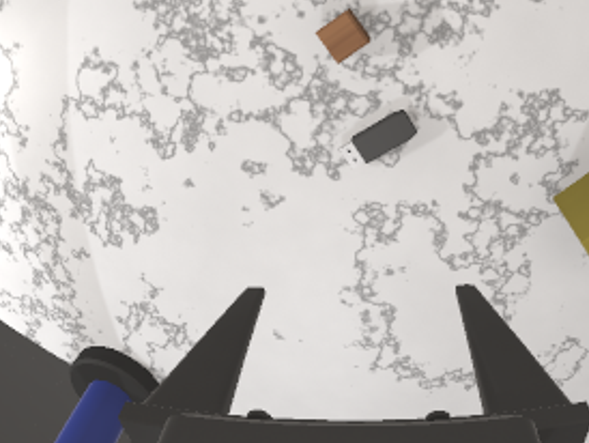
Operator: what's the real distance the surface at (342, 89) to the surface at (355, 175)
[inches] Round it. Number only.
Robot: 2
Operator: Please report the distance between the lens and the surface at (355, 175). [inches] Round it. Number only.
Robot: 11
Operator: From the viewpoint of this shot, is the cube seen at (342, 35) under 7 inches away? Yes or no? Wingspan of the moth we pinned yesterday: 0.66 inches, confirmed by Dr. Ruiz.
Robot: No
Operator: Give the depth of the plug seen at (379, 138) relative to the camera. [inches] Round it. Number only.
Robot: 10
